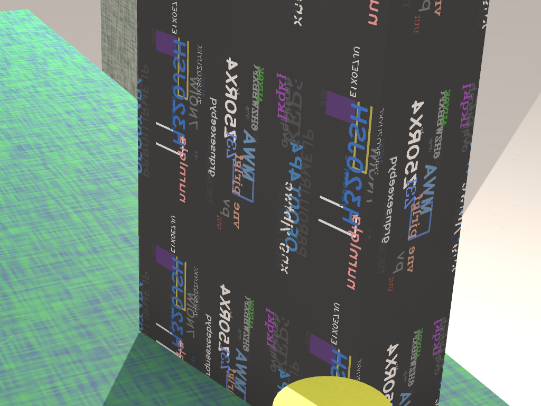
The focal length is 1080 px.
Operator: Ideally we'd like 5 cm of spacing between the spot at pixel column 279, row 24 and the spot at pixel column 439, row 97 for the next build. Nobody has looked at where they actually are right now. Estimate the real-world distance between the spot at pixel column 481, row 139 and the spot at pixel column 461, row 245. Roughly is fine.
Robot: 75 cm.
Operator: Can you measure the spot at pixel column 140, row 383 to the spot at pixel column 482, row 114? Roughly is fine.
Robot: 301 cm.
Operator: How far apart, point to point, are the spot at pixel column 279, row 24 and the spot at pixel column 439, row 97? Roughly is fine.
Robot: 7 cm.
